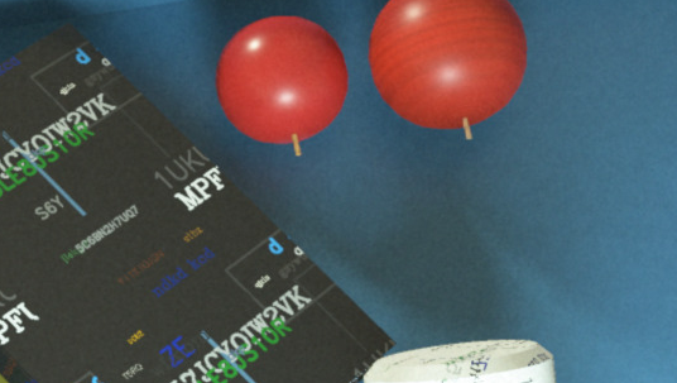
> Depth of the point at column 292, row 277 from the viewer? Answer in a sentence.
Relative to the camera, the point at column 292, row 277 sits at a depth of 1065 millimetres.
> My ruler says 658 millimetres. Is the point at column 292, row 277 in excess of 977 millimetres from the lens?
no
